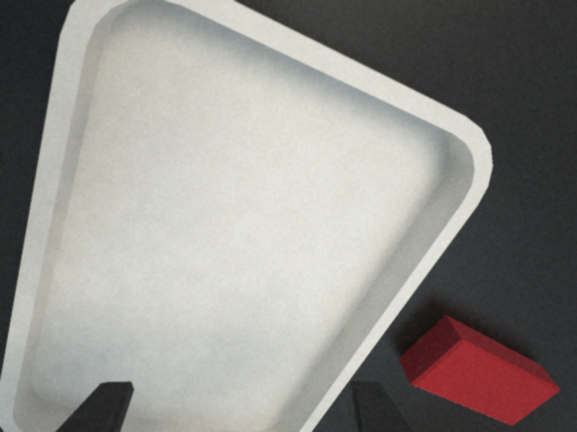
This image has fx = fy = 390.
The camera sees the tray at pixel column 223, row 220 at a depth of 14cm.
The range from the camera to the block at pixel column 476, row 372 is 18cm.
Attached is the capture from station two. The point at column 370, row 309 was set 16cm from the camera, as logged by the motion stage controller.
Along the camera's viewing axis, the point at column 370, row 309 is 16cm out.
